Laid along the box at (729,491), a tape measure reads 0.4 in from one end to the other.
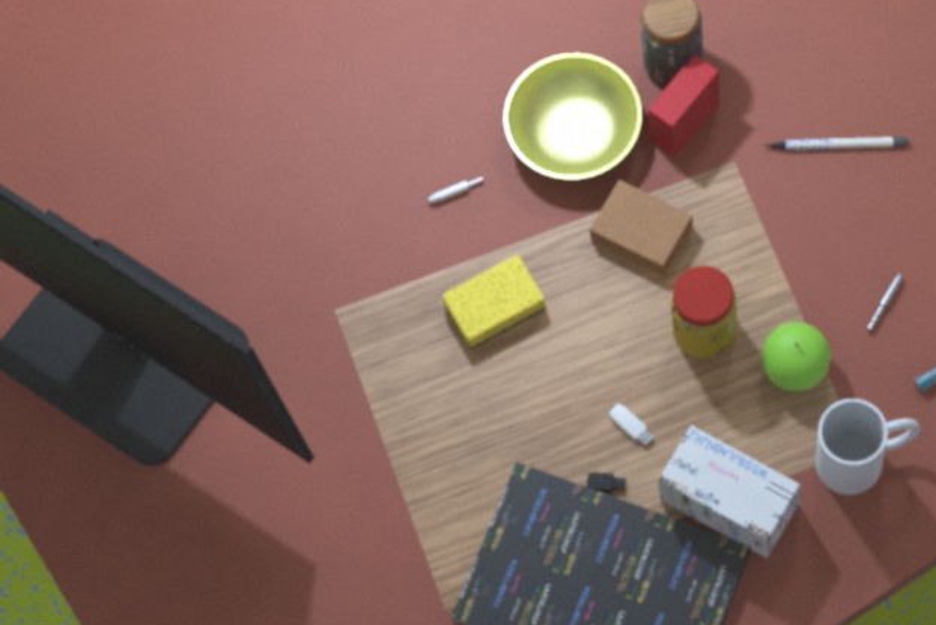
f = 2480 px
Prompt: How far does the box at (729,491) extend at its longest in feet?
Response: It looks closer to 0.4 feet, so I'd double-check that 0.4 in.

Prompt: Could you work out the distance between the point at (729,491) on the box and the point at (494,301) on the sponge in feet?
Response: approximately 1.1 feet

